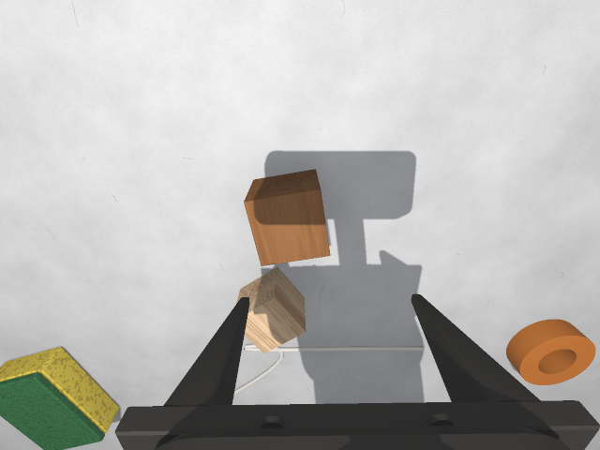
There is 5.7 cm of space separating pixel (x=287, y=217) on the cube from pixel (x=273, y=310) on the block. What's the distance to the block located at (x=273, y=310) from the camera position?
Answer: That's 15.5 cm.
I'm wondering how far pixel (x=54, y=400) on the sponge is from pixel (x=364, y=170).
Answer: I get 24.6 cm.
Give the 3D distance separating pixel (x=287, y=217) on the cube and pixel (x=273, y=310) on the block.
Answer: Straight line: 5.7 cm.
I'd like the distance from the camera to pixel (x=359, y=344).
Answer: The camera is 20.8 cm from pixel (x=359, y=344).
